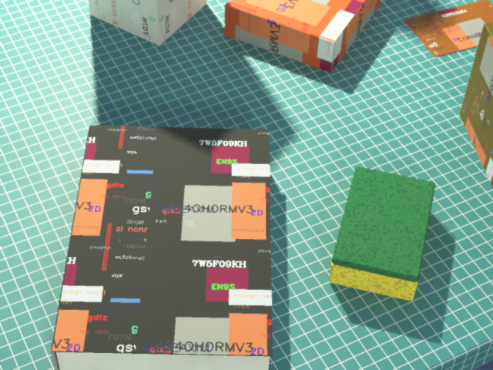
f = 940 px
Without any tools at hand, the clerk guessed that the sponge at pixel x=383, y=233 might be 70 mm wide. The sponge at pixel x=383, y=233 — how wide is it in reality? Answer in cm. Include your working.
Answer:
Depth ≈ 62.7 cm
Edge pixels: (341, 223), (425, 242)
Apparent size = √((425 − 341)² + (242 − 223)²) = 86 px
Real size = depth × apparent size / focal length = 62.7 × 86 / 940 = 5.7 cm
